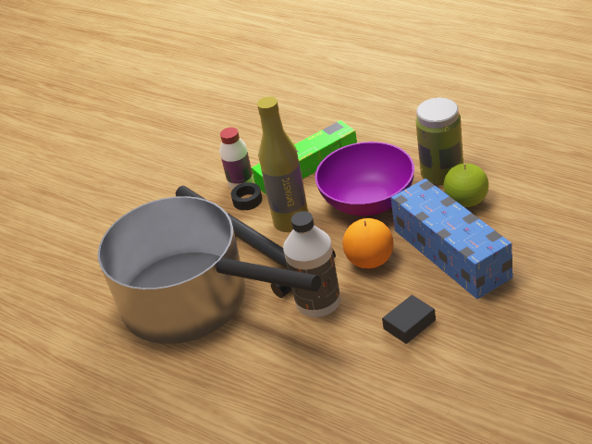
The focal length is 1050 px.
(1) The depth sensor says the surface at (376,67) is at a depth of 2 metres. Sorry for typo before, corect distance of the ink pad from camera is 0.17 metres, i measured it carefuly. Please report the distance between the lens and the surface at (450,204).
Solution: 1.56 metres
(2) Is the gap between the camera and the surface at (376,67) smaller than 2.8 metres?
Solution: Yep
